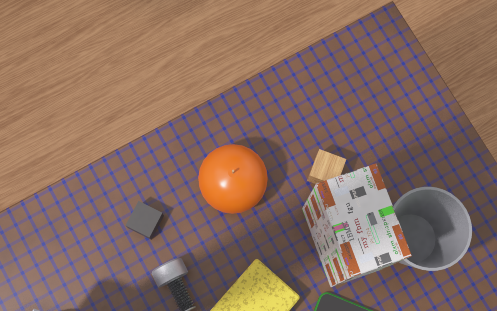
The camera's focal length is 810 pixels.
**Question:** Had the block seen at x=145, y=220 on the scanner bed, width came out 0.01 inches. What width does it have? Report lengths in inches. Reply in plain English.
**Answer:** About 1.3 inches, going by the photo. Is 0.01 inches a typo?

